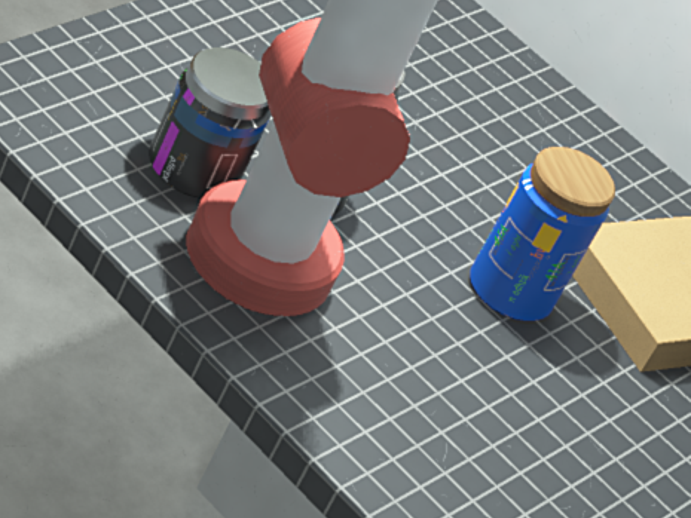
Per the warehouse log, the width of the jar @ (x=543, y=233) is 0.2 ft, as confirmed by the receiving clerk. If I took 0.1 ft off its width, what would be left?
0.1 ft
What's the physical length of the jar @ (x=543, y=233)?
0.4 ft
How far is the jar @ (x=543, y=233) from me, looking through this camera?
5.6 ft
